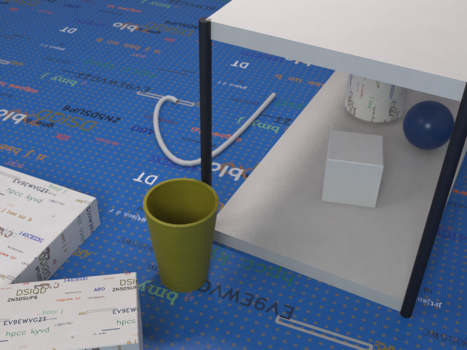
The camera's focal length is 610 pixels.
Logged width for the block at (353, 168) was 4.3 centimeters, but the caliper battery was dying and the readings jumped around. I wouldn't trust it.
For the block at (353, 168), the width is 5.8 centimeters.
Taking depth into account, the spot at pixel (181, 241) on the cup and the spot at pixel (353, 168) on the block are 20.8 centimeters apart.
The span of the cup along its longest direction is 10.6 centimeters.
